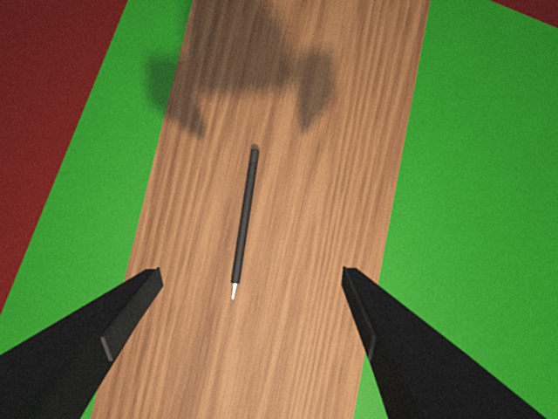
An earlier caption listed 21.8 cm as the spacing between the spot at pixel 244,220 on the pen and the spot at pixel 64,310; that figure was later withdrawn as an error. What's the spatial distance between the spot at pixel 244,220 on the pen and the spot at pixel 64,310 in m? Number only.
0.173
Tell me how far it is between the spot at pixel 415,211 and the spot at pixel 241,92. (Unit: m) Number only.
0.202
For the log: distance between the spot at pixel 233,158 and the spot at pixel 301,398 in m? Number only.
0.227
